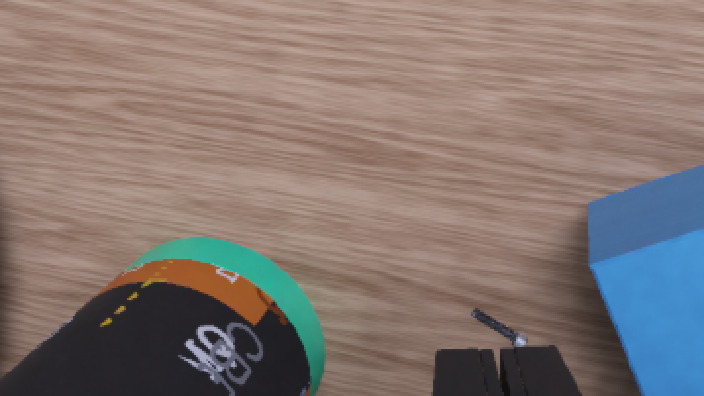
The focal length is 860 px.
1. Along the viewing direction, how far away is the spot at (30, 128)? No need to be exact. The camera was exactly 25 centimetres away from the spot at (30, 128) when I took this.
It's 25 centimetres away.
